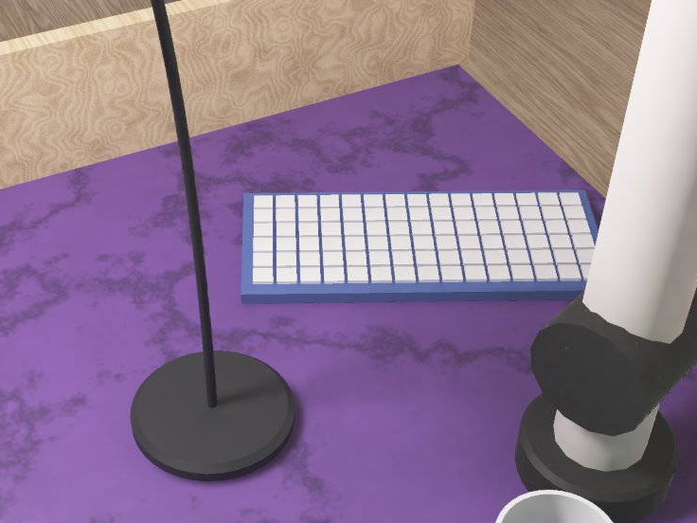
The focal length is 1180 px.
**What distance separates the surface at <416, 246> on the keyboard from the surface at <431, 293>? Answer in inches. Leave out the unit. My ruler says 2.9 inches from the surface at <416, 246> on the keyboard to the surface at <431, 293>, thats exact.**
2.9

